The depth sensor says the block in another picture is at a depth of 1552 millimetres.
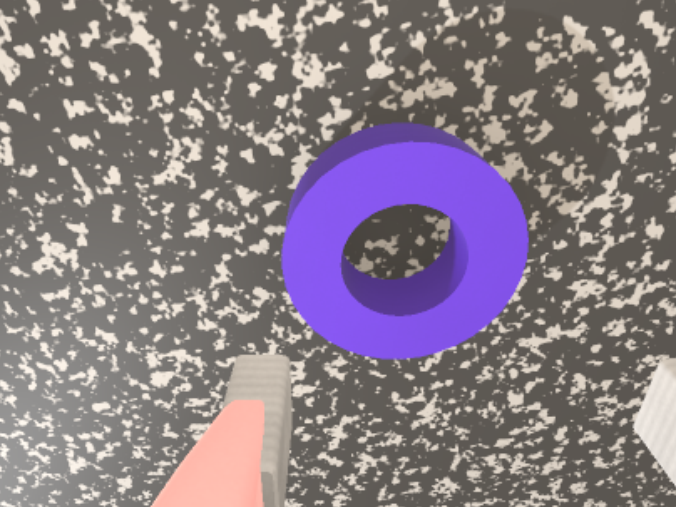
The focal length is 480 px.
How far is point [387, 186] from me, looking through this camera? Point [387, 186] sits about 110 millimetres away.
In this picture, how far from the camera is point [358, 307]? Somewhere near 125 millimetres.
